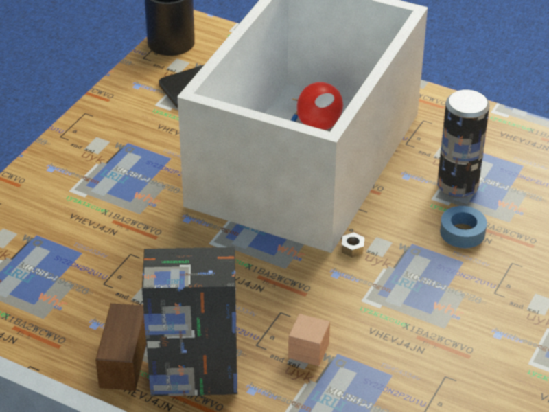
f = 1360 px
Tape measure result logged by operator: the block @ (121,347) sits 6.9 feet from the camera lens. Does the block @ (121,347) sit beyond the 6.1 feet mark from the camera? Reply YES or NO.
YES
